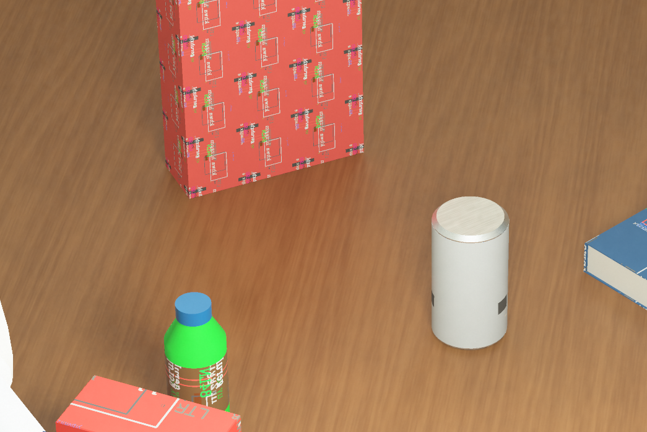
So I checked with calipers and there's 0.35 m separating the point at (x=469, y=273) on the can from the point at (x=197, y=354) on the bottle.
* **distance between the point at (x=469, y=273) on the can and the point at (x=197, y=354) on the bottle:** 0.35 m
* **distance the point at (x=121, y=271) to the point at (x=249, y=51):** 0.32 m
